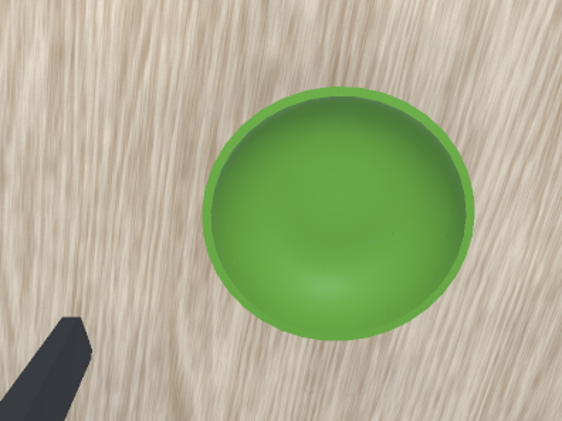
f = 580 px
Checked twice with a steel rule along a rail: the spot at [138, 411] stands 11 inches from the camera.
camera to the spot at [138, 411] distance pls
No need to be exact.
The depth is 11 inches.
